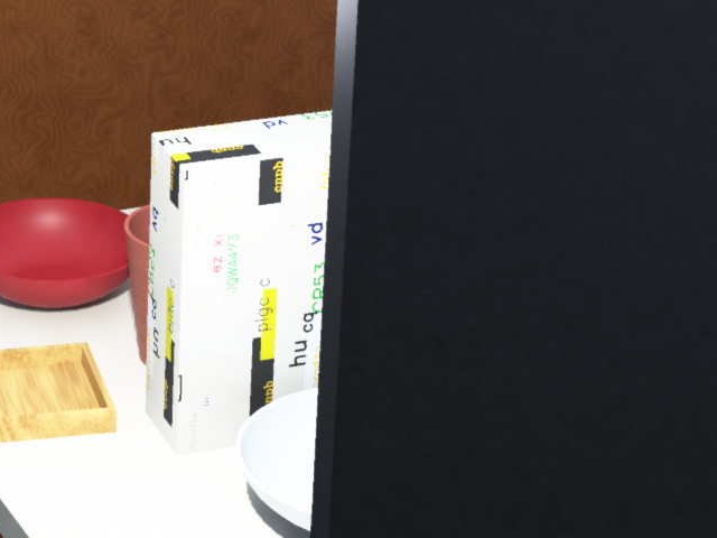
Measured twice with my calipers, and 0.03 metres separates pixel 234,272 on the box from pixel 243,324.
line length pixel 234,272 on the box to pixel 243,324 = 0.03 metres
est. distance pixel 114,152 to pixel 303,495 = 0.54 metres
